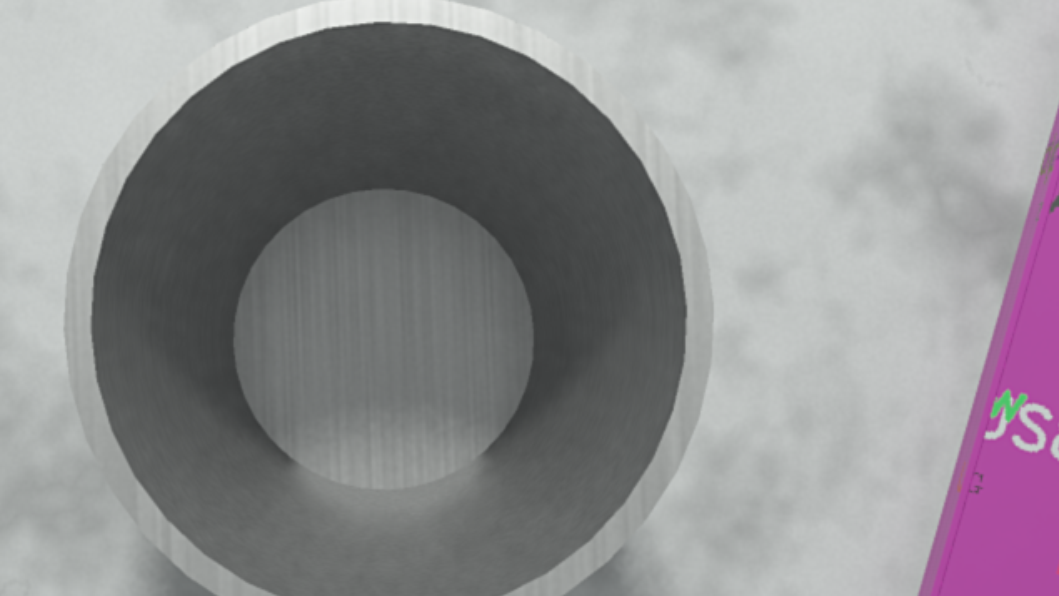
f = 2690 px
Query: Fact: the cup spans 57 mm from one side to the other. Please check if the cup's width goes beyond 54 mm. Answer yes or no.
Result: Yes
